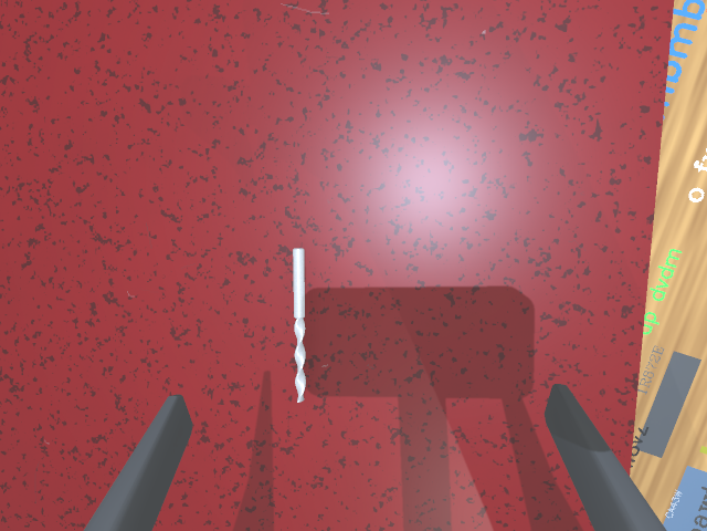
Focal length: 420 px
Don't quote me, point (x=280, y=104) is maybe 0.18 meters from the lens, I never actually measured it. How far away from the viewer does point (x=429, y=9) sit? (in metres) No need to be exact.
approx. 0.19 meters
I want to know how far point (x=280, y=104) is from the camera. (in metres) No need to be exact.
approx. 0.2 meters
